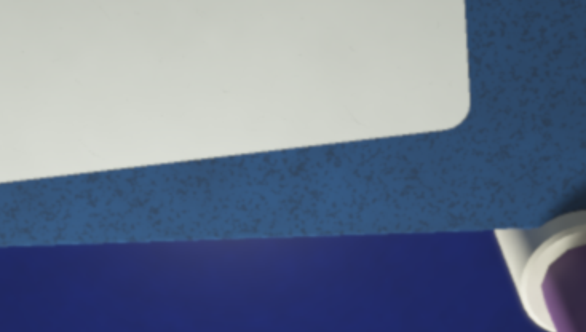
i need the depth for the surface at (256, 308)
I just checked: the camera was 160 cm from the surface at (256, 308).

It's 160 cm away.

